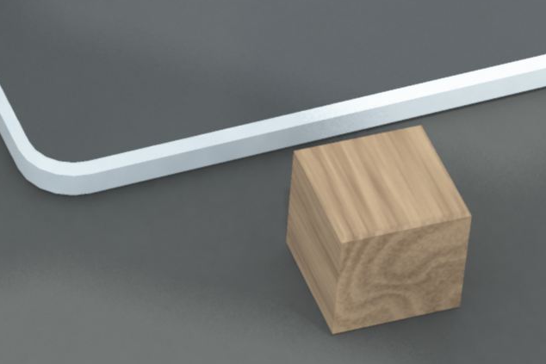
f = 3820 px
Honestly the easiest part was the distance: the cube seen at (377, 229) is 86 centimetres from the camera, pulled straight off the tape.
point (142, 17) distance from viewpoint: 94 centimetres.
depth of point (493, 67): 93 centimetres.
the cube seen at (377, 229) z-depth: 86 centimetres.
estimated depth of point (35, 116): 91 centimetres.
